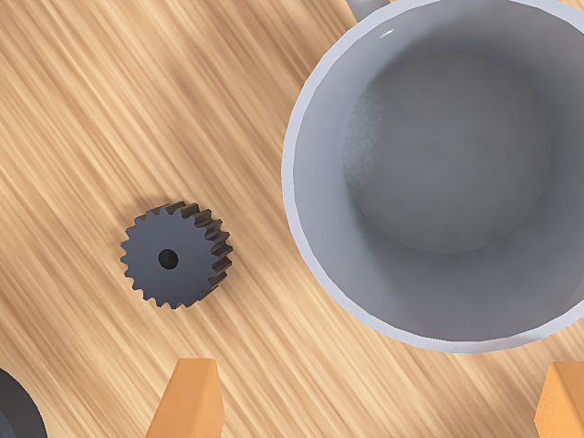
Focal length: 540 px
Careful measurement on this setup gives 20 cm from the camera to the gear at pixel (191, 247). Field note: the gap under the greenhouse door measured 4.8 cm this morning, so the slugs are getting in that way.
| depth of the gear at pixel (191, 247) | 20 cm |
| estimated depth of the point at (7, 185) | 23.2 cm |
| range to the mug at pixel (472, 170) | 18.4 cm |
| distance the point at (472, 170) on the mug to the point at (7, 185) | 18.7 cm |
